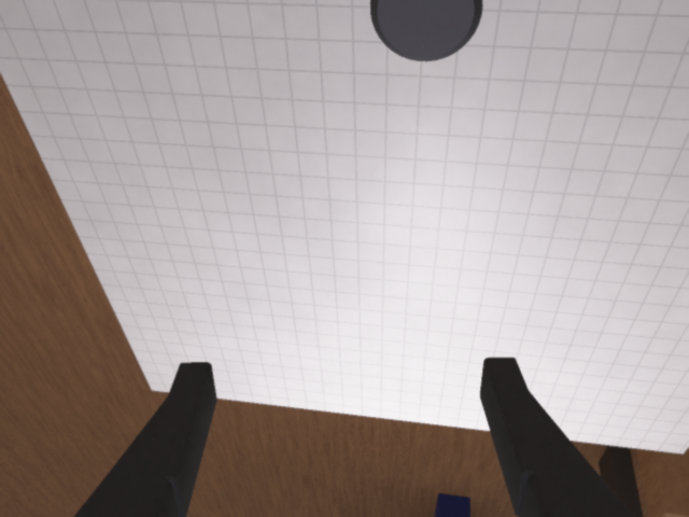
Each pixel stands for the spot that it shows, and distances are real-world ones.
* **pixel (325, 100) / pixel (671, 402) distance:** 53 cm
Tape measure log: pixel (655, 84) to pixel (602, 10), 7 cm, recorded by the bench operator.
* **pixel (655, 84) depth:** 42 cm
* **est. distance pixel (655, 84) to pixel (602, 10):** 7 cm
